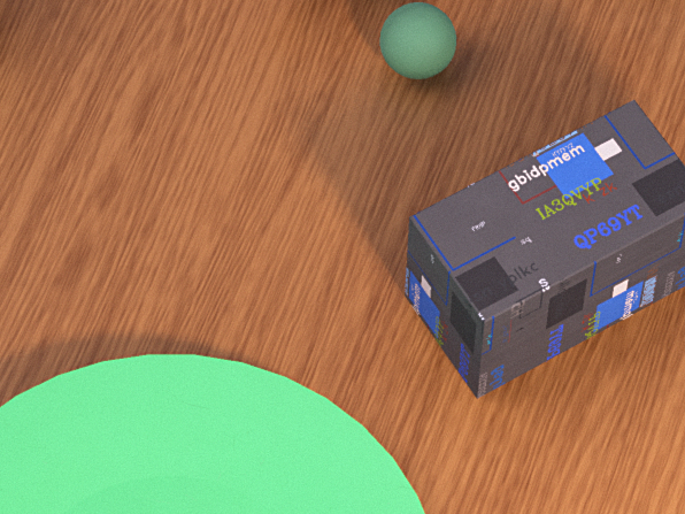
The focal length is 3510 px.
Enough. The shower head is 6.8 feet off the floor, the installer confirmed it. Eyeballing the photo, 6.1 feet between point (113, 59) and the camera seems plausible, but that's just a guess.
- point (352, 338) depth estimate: 5.6 feet
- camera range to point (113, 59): 5.8 feet
